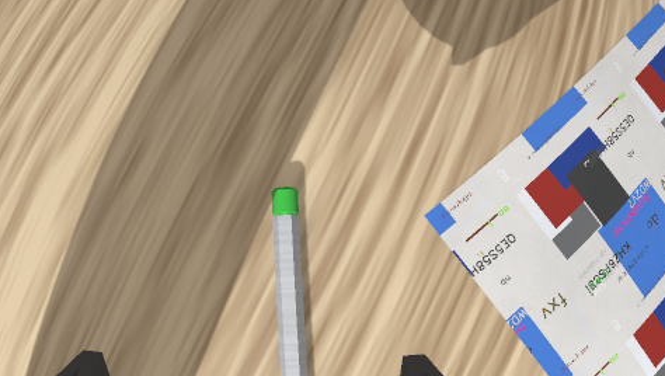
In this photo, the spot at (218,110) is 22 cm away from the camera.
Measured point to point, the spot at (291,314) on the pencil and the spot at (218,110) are 9.9 cm apart.
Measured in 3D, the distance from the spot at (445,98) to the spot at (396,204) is 5.5 cm.
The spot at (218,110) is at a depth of 22 cm.
